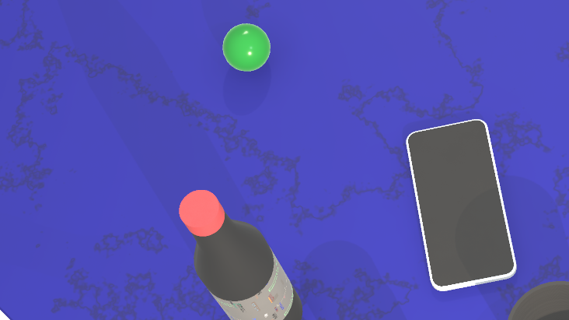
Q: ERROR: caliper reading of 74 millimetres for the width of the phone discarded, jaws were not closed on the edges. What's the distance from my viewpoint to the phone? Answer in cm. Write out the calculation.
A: Physical span ≈ 7.4 cm
Opposite edges: (419, 213), (501, 196)
Apparent span = sqrt((501 - 419)^2 + (213 - 196)^2) = 84 px
Focal length ≈ 1370 px
Distance from the camera = focal length * physical span / apparent span = 1370 * 7.4 / 84 = 120.7 cm
